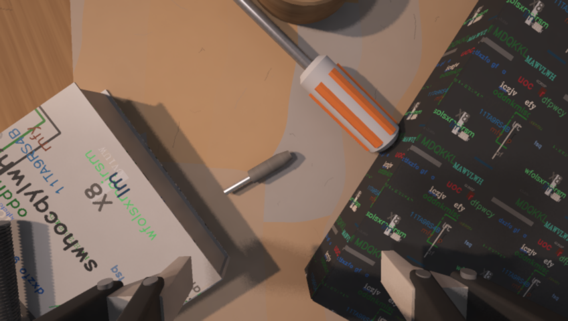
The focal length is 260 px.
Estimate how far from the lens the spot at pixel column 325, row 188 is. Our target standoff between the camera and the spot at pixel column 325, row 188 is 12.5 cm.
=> Looks like 16 cm.
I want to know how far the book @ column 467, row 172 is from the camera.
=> Around 13.1 cm.
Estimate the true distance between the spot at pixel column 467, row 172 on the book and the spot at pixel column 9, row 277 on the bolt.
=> 22.7 cm
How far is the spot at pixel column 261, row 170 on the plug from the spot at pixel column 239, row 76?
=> About 5.5 cm, straight-line.
